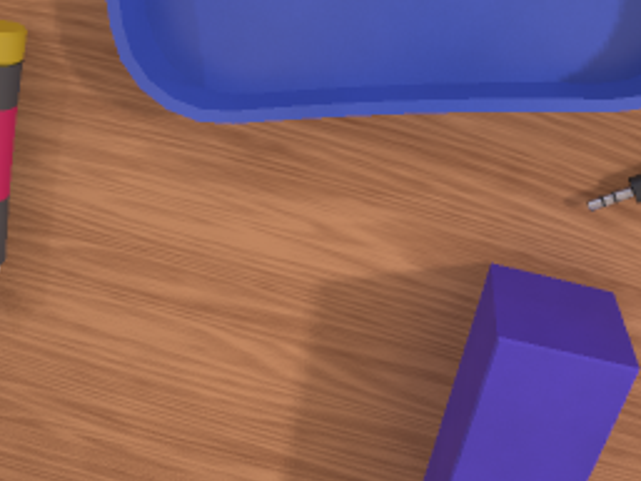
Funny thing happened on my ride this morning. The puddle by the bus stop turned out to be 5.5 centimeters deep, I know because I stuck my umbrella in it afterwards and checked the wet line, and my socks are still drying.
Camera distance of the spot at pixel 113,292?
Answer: around 25.7 centimeters
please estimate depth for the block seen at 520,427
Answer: around 20.4 centimeters
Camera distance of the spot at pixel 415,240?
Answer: around 23.4 centimeters
